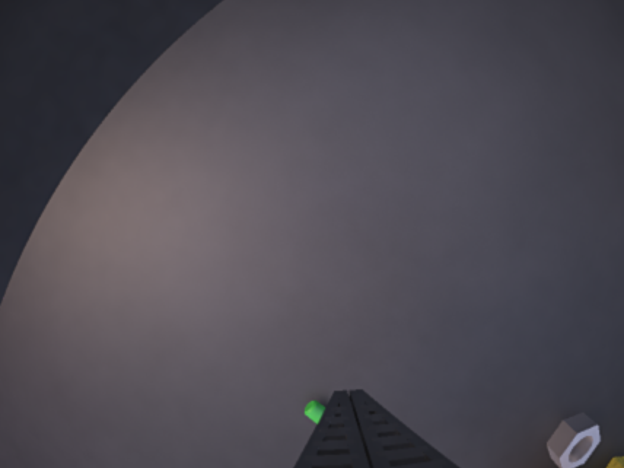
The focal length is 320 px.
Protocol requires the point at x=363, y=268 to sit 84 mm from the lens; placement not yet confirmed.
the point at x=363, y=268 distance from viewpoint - 134 mm
